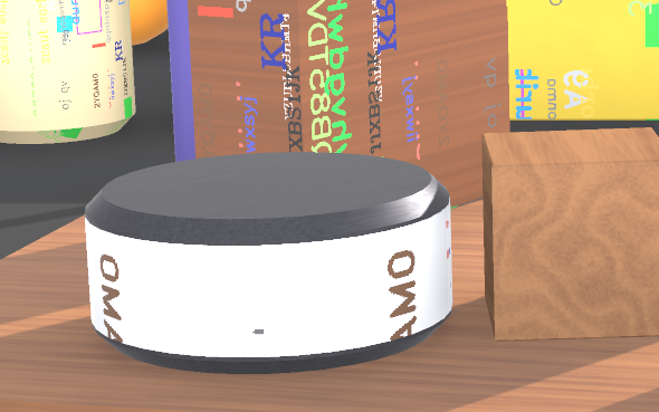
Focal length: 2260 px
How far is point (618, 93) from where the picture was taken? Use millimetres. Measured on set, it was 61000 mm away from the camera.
That 61000 mm doesn't fit this picture. I'd estimate 847 mm.

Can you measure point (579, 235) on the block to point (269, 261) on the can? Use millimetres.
73 mm

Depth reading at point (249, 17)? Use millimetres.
603 mm

